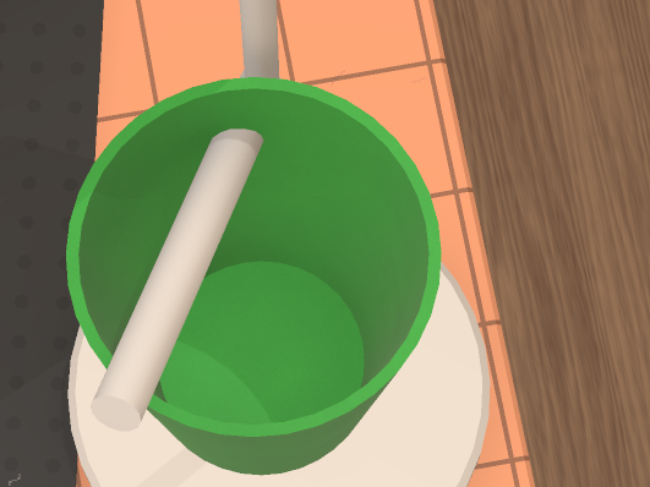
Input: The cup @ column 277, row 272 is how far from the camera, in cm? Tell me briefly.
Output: That's 76.1 cm.
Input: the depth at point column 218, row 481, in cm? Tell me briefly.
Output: 101 cm from the camera.
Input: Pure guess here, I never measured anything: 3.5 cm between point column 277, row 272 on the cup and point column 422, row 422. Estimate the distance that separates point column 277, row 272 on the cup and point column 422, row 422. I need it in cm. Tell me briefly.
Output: approx 26.7 cm
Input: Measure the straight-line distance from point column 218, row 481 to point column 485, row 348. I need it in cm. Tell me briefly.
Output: About 11.2 cm, straight-line.
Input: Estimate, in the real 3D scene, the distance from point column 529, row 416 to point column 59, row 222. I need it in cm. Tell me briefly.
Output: approx 95.5 cm
